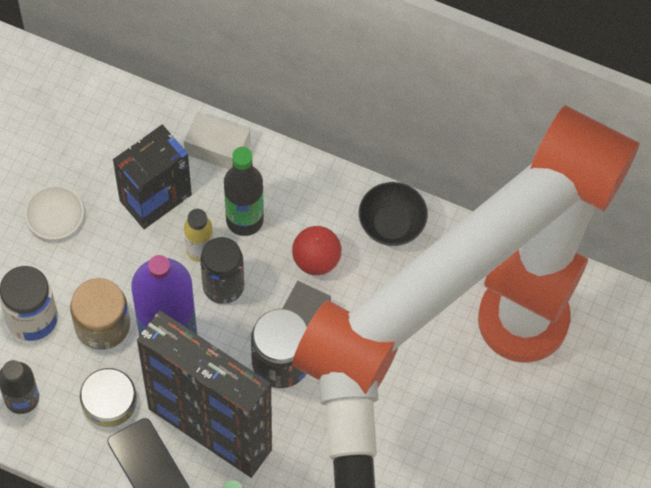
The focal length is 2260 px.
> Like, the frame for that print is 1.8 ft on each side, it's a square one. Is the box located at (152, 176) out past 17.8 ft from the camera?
No
